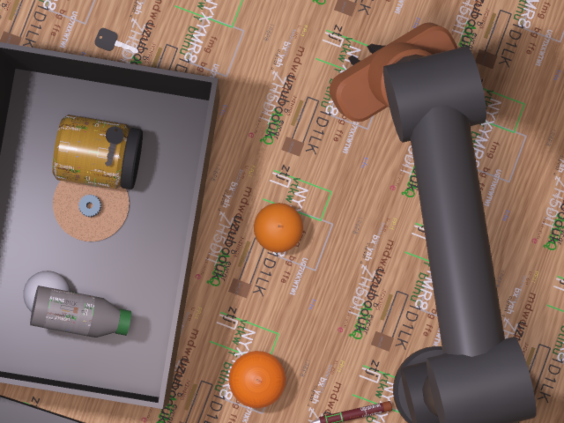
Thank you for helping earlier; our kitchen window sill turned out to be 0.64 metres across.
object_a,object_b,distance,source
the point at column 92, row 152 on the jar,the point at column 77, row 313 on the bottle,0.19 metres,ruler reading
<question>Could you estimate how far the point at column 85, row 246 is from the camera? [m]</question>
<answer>2.18 metres.</answer>
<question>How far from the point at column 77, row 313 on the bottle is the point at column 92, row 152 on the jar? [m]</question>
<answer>0.19 metres.</answer>
